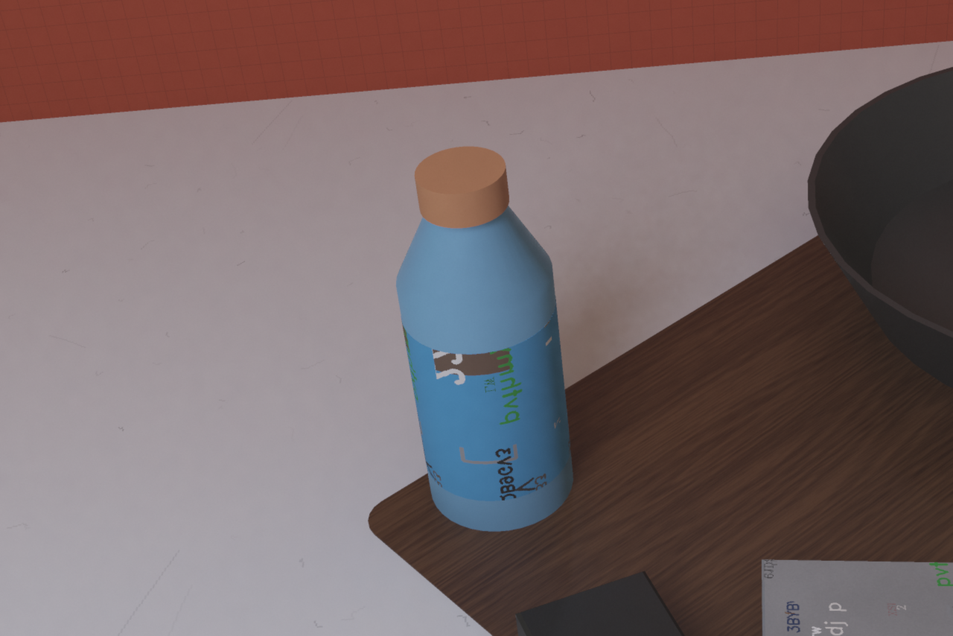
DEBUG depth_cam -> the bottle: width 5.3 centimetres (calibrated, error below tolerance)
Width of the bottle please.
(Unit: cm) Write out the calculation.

True size = 5.3 cm (given)
Answer: 5.3 cm
